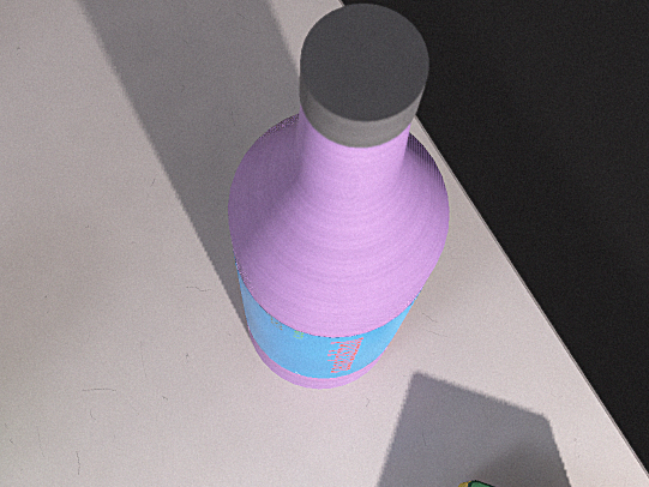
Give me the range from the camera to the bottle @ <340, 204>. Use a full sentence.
Relative to the camera, the bottle @ <340, 204> sits at a depth of 28.8 centimeters.
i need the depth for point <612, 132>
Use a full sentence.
The z-distance from the camera to point <612, 132> is 155.4 centimeters.
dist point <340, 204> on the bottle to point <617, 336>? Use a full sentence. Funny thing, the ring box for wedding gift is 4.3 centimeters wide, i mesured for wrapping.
The vector from point <340, 204> on the bottle to point <617, 336> has a length of 126.3 centimeters.
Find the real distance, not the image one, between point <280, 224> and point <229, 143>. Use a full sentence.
Measured in 3D, the distance from point <280, 224> to point <229, 143> is 24.5 centimeters.
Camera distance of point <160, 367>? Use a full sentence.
The camera is separated from point <160, 367> by 51.3 centimeters.
